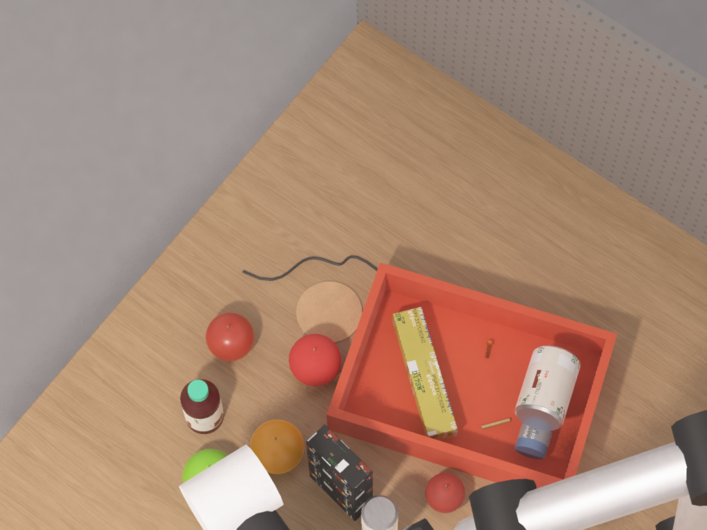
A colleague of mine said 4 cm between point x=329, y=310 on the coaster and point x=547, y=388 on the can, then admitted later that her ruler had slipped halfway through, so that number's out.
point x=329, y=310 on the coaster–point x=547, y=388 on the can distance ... 39 cm
